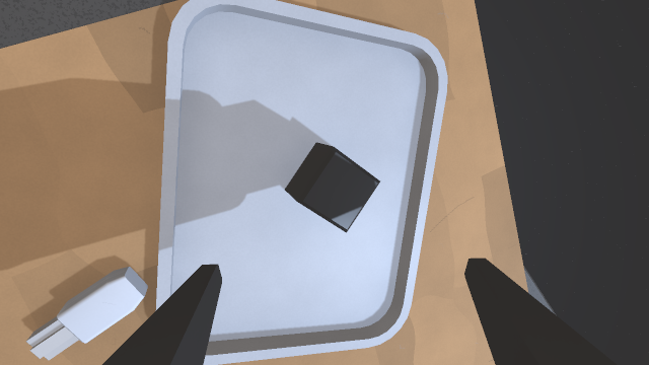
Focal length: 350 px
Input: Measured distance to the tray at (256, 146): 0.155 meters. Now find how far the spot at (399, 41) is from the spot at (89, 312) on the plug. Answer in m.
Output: 0.172 meters
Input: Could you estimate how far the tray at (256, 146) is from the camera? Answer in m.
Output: 0.155 meters
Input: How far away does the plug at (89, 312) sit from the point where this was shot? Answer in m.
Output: 0.136 meters
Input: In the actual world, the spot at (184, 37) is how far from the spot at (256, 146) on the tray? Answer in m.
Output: 0.051 meters
